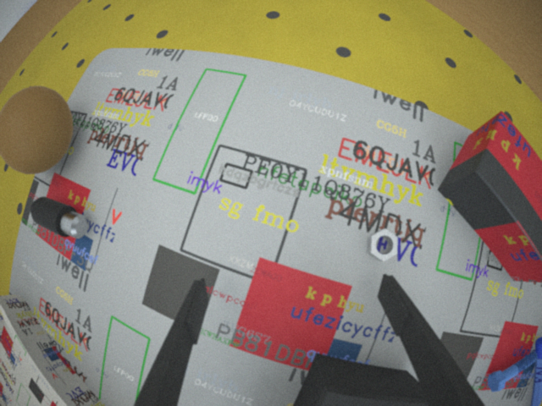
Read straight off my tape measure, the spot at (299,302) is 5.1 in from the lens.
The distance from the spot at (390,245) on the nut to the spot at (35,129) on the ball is 8.9 in.
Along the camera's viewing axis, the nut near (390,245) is 5 in out.
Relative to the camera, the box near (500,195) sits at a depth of 3.6 in.
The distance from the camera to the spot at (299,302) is 5.1 in.
